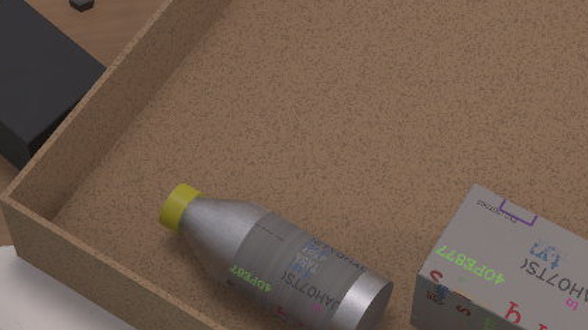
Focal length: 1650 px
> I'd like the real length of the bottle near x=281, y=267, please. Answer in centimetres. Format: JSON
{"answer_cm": 15}
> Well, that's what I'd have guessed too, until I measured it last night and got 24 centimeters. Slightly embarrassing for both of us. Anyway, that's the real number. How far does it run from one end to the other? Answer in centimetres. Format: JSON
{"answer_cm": 24}
